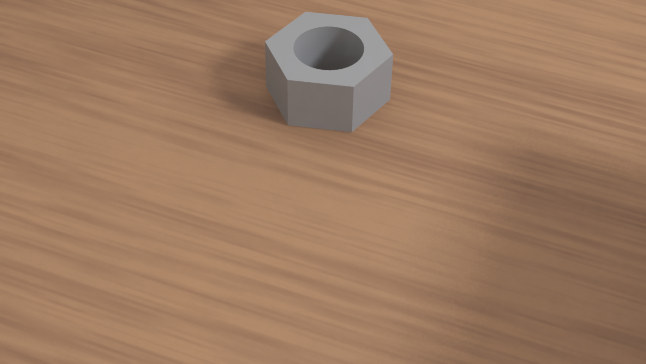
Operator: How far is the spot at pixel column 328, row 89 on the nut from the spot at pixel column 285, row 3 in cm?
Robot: approximately 7.7 cm
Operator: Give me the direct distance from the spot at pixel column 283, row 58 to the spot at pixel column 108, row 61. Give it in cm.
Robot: approximately 7.1 cm
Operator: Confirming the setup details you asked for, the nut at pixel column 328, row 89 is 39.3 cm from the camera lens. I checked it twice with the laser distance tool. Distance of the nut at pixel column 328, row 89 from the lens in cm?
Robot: 39.3 cm
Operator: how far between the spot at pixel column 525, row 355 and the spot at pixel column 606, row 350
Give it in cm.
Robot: approximately 2.3 cm
